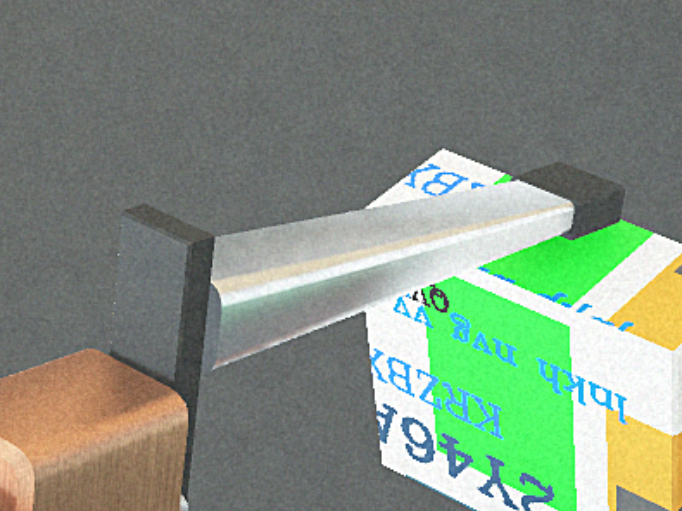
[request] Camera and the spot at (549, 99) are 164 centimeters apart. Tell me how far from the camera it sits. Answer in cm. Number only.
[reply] 164
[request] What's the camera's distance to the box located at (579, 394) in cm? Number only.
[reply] 42.6
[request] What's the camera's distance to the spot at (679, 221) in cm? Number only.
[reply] 162
